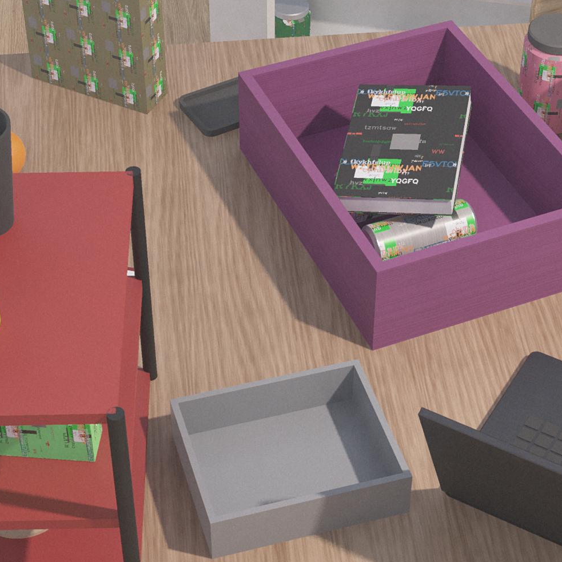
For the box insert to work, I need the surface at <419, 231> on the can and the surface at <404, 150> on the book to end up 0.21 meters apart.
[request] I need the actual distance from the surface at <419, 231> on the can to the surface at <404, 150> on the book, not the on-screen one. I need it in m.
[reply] 0.1 meters
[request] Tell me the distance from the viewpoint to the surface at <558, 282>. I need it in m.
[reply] 1.77 meters
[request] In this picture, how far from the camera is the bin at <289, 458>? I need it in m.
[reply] 1.59 meters
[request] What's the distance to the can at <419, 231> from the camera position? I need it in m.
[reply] 1.78 meters
